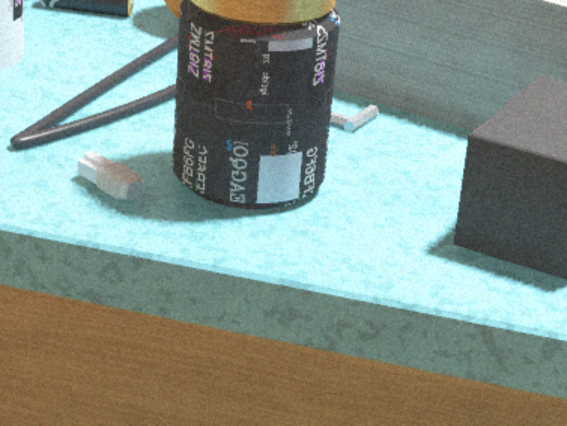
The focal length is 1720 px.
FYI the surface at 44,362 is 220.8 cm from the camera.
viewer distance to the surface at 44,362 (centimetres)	220.8
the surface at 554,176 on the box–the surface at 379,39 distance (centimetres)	21.6
